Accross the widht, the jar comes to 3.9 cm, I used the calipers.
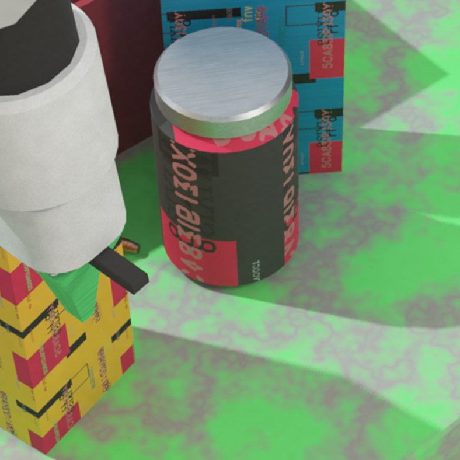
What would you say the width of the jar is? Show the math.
Physical span = 3.9 cm (from the question)
There's nothing to calculate: the width is 3.9 cm.
